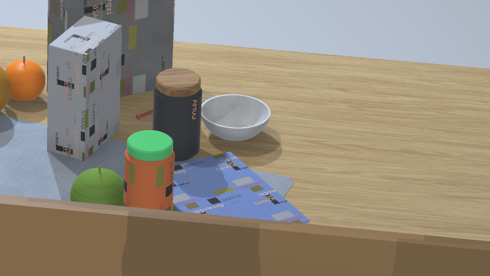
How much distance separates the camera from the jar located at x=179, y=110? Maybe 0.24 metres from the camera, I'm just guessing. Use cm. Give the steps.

Real size ≈ 12.7 cm
Edge pixels: (175, 161), (178, 68)
Size in pixels = √((178 − 175)² + (161 − 68)²) = 93 px
Focal length ≈ 2720 px
Distance = focal length × real size ÷ size in pixels = 2720 × 12.7 ÷ 93 = 371.4 cm
